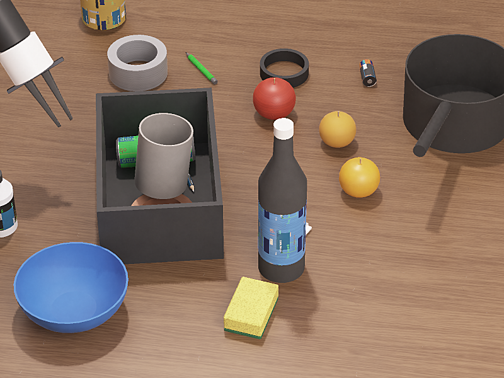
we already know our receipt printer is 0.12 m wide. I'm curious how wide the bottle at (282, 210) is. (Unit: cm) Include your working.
Depth ≈ 243.6 cm
Opposite edges: (258, 200), (306, 200)
Size in the image = 306 - 258 = 48 px
Focal length ≈ 1570 px
Real size = depth × size in the image / focal length = 243.6 × 48 / 1570 = 7.4 cm
